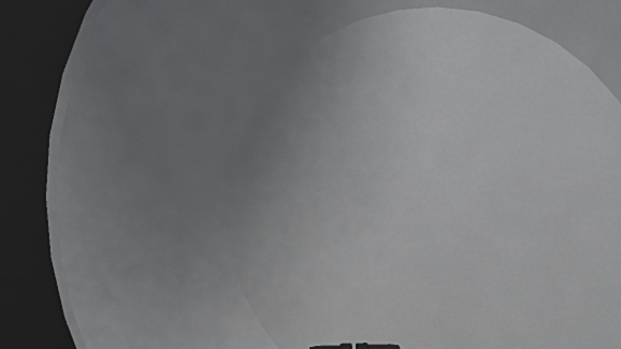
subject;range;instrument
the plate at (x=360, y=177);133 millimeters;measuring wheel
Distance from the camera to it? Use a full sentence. The depth of the plate at (x=360, y=177) is 133 millimeters.
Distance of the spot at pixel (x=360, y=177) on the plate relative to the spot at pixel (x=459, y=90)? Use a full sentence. Measured point to point, the spot at pixel (x=360, y=177) on the plate and the spot at pixel (x=459, y=90) are 30 millimeters apart.
